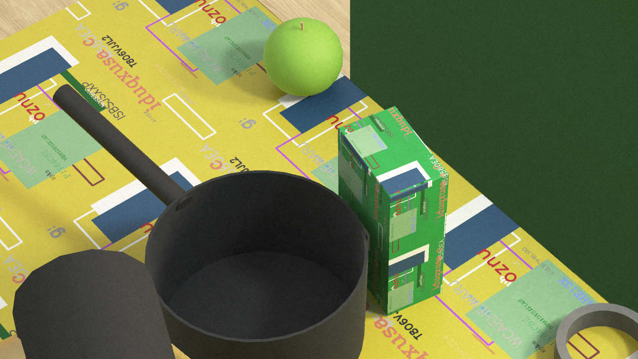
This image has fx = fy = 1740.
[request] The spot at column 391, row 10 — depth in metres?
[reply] It's roughly 2.229 metres from the lens.
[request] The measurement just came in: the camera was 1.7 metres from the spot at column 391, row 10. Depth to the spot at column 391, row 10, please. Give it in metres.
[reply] 1.7 metres, as you mentioned.
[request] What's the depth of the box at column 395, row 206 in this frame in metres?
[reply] Depth: 1.174 metres.
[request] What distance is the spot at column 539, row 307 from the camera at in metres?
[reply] 1.264 metres from the camera.
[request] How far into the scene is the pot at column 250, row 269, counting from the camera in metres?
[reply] 1.288 metres from the camera.
